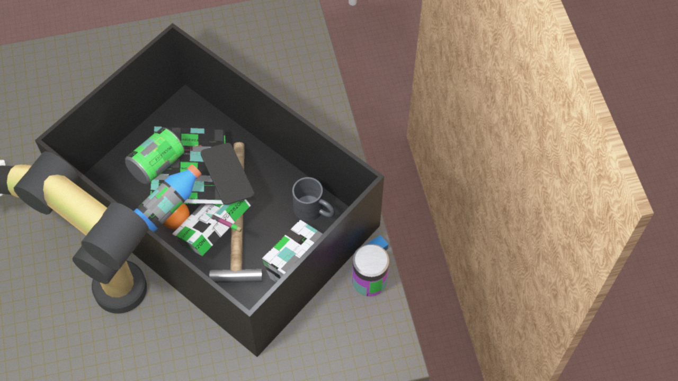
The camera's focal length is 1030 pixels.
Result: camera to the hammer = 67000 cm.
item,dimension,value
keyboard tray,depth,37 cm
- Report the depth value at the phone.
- Around 220 cm.
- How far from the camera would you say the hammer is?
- Roughly 221 cm. The 67000 cm figure must have the wrong number or unit.
